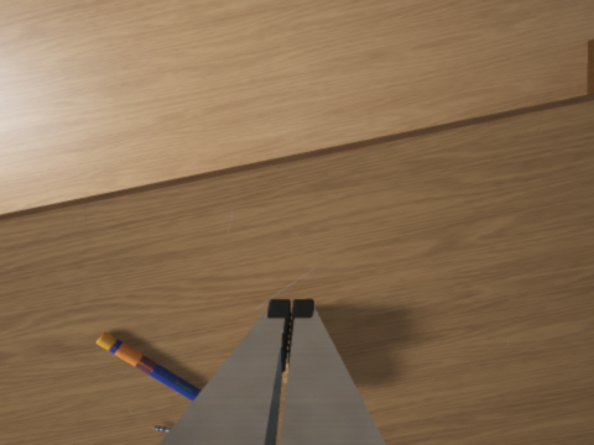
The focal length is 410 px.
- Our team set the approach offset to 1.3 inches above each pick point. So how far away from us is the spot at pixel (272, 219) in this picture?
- 10.5 inches.
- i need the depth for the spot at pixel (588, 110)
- 9.3 inches.
